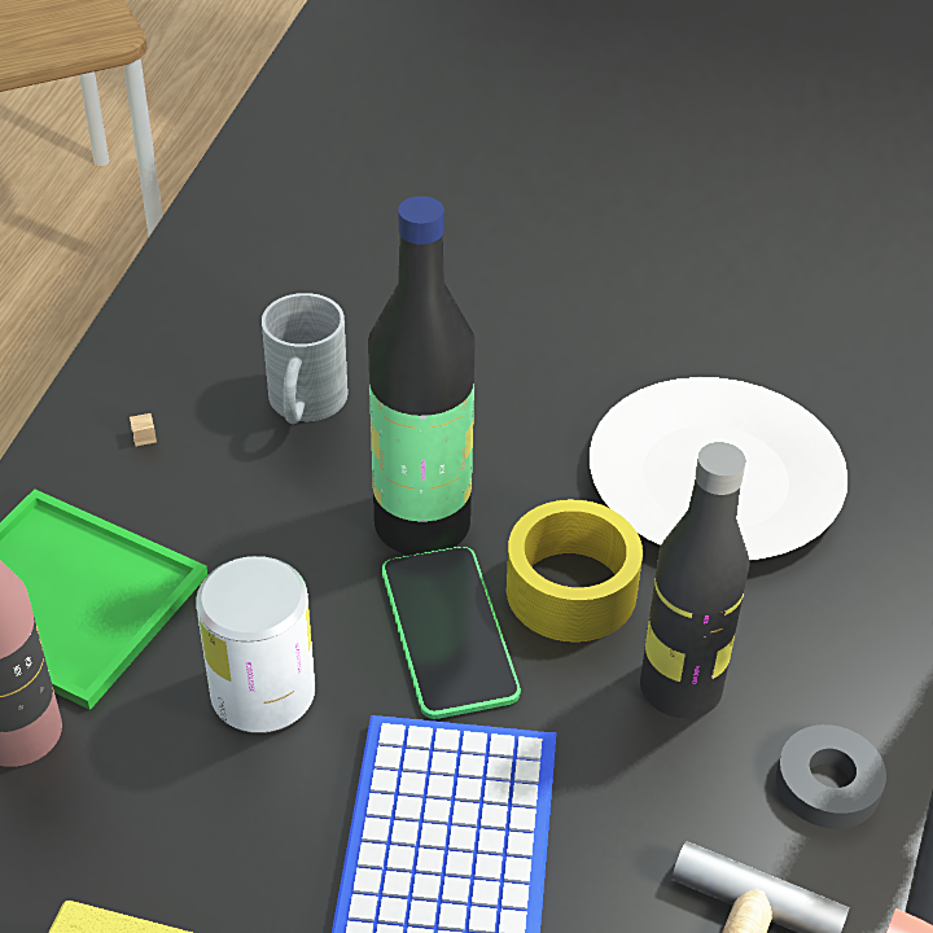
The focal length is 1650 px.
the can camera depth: 108 cm.
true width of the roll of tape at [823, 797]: 7 cm.
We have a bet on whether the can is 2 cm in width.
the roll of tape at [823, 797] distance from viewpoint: 110 cm.
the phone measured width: 7 cm.
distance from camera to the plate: 138 cm.
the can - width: 7 cm.
